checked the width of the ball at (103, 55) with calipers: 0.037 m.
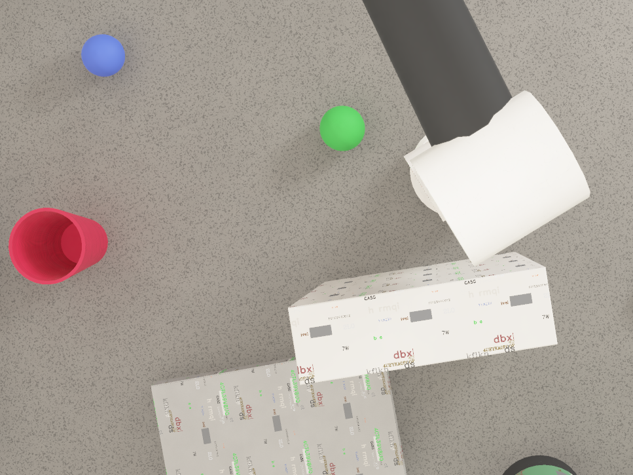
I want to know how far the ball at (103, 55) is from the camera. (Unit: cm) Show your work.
Real size ≈ 3.7 cm, as given
Endpoints: (81, 55), (124, 55)
Size in the image = 124 − 81 = 43 px
Focal length ≈ 1080 px
Distance from the camera = focal length × real size ÷ size in the image = 1080 × 3.7 ÷ 43 = 92.9 cm
